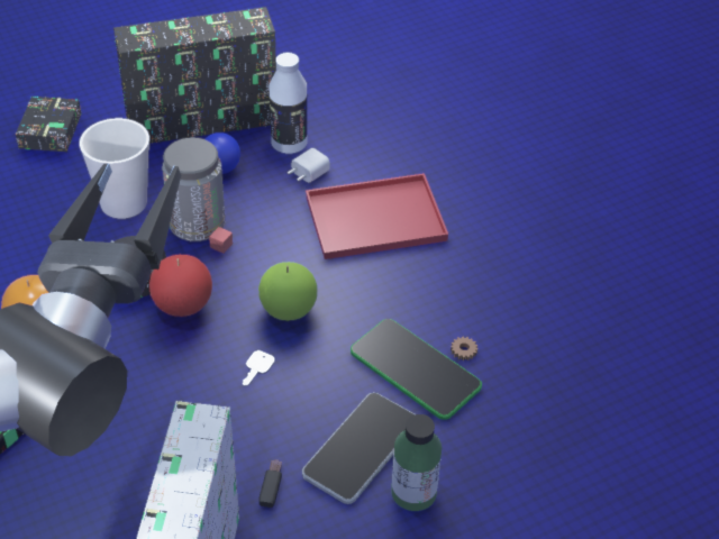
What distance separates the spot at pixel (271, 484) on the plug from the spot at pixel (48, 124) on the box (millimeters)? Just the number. 682
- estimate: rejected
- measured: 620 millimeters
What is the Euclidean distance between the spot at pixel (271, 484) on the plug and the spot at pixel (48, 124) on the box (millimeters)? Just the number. 620
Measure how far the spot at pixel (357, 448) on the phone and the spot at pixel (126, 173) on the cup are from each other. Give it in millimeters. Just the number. 438
